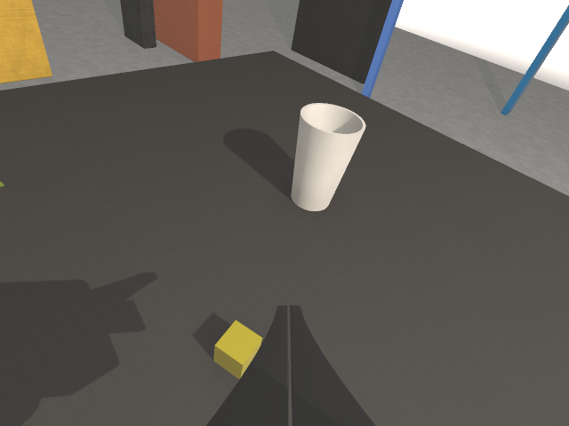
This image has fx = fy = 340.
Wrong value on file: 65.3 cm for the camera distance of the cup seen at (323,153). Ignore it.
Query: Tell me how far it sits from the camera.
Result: About 33.7 cm.
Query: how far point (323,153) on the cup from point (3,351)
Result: About 29.5 cm.
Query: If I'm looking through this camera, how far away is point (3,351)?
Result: About 23.2 cm.
